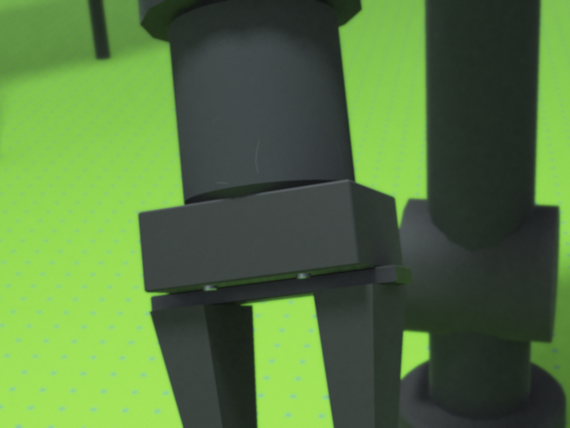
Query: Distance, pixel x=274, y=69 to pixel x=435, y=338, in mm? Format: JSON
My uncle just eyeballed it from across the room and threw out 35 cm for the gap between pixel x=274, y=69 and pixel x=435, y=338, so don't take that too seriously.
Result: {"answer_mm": 514}
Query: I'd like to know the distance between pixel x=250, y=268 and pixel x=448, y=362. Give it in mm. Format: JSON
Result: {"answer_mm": 508}
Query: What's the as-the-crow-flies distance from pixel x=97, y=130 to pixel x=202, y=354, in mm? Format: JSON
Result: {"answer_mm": 1339}
